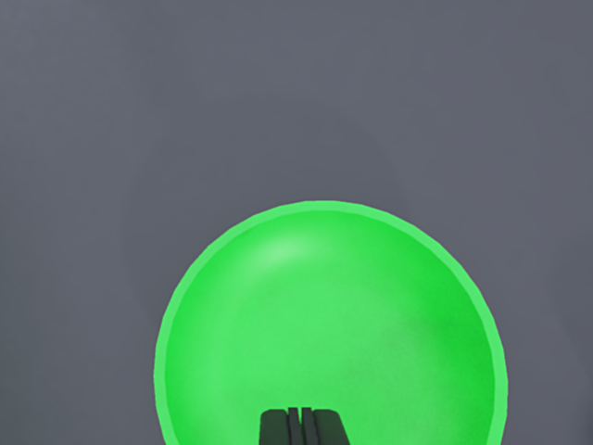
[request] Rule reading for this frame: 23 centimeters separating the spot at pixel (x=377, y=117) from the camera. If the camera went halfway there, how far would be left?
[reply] That would be 11.5 centimeters.
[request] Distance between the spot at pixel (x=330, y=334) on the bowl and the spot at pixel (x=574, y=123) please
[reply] I get 14.4 centimeters.
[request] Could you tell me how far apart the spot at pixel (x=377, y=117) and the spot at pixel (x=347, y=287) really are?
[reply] Straight line: 8.4 centimeters.
